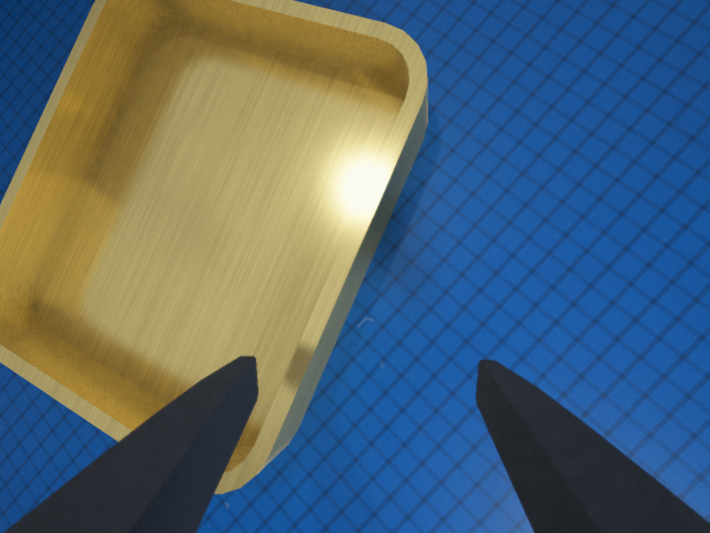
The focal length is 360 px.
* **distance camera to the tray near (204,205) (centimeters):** 18.8
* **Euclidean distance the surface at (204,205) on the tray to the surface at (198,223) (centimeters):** 1
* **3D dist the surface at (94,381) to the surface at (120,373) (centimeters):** 1.5
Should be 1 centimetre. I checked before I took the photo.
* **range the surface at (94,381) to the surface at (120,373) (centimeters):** 1
